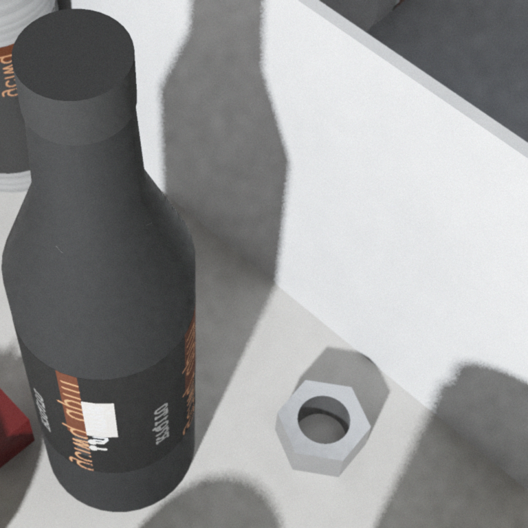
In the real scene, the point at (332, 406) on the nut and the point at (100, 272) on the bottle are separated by 17.8 cm, point to point.
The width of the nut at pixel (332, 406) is 3.6 cm.
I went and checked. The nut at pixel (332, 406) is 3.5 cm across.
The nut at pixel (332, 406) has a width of 3.5 cm.
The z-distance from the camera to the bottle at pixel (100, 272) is 32.7 cm.
